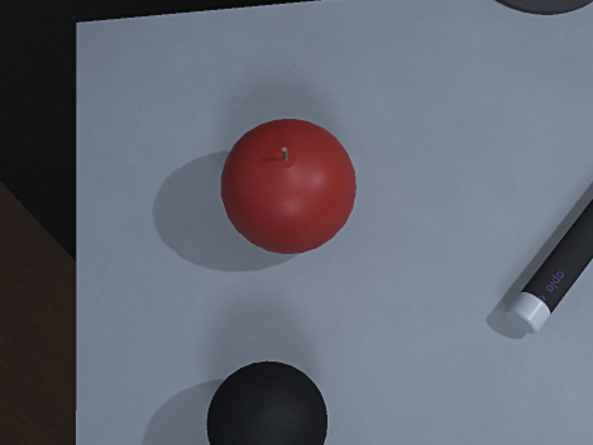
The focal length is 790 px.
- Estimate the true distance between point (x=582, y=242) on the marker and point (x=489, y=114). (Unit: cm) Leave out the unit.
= 9.6
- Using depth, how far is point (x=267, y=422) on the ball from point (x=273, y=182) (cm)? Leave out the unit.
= 11.2
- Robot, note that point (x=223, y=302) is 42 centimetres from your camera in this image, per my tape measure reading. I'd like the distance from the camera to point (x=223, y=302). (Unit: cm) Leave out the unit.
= 42
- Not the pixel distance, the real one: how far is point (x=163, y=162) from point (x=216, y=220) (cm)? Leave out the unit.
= 4.8
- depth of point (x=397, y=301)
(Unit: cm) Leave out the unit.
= 41.7
